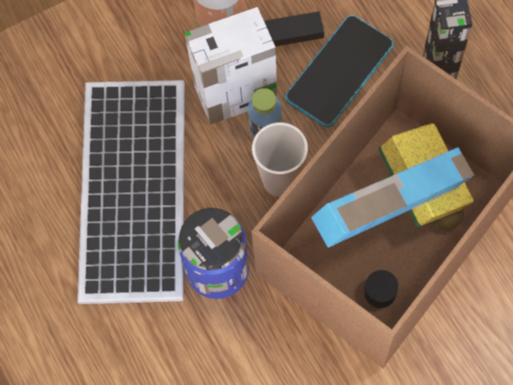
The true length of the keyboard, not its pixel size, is 30cm.
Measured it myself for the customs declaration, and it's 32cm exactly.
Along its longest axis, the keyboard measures 32cm.
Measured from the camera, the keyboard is 162cm away.
